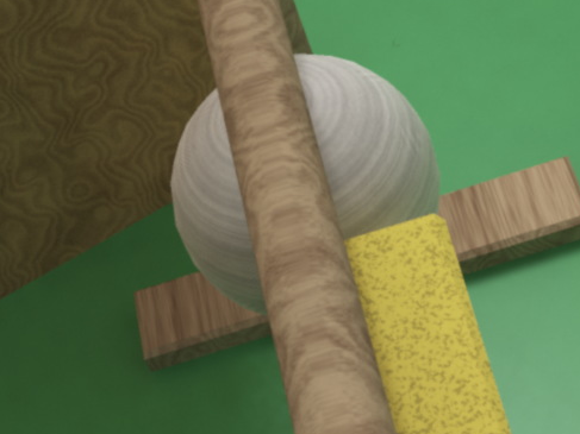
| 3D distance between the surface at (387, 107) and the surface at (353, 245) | 4.7cm. |
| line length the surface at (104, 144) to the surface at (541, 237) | 15.7cm. |
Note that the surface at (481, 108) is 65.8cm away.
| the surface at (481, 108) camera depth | 65.8cm. |
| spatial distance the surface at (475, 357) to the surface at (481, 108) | 31cm. |
